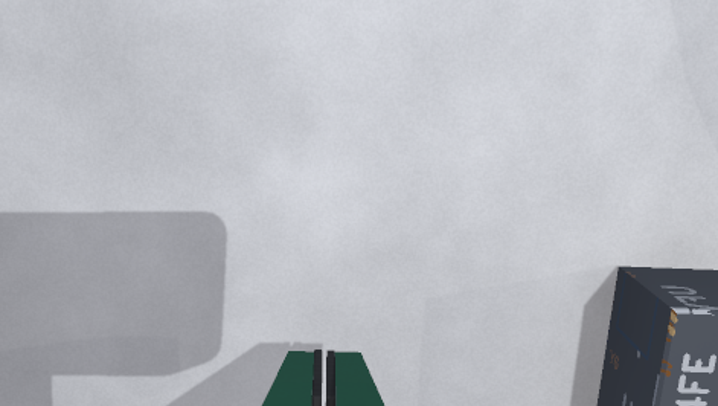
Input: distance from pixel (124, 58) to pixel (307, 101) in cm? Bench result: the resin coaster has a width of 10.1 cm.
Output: 4.8
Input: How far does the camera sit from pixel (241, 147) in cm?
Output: 16.6
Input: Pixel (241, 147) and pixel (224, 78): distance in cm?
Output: 1.8
